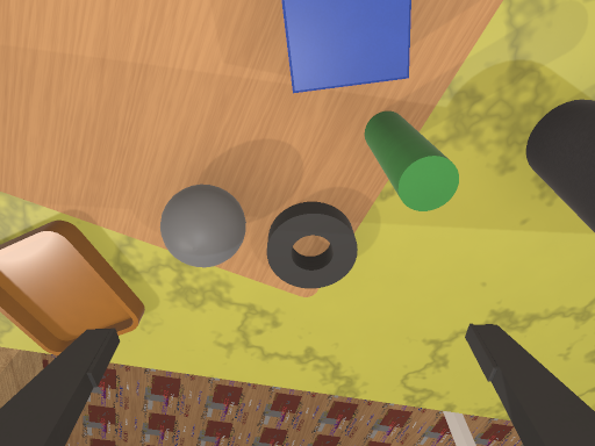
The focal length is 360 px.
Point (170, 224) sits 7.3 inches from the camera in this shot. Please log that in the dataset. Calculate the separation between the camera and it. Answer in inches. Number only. 7.3
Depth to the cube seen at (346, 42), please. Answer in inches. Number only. 5.5
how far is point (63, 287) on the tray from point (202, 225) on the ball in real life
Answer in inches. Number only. 5.6
